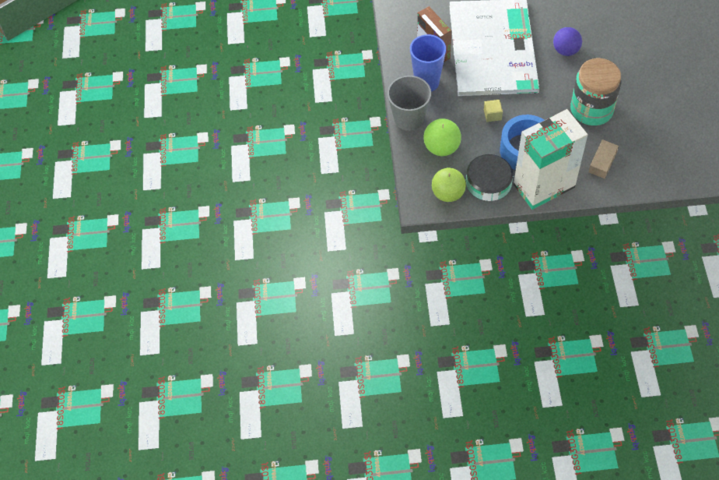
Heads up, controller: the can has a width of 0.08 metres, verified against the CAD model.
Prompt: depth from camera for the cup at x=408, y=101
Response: 2.05 metres

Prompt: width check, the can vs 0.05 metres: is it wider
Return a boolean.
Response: True

